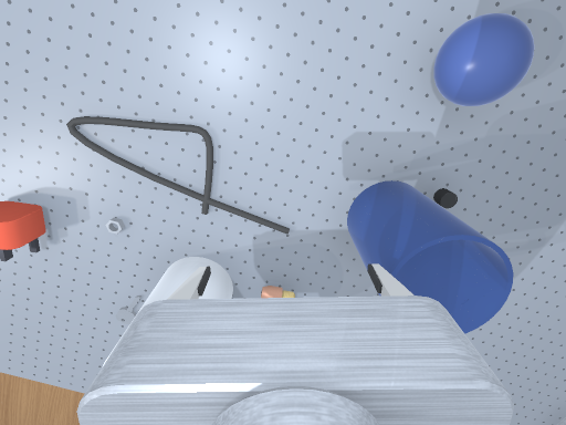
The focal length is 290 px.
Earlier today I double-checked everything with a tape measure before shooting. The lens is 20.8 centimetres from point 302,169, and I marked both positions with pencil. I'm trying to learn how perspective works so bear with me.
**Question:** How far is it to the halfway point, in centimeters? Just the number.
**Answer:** 10.4

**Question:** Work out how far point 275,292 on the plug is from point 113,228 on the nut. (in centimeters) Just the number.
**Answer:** 13.7

